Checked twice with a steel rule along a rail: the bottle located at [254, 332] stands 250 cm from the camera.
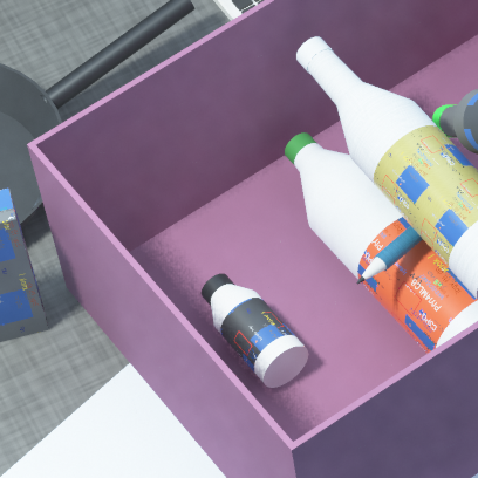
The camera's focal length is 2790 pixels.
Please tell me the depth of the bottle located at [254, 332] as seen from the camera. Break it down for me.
Depth = 250.0 cm (given)
There's nothing to calculate: the depth is 250.0 cm.
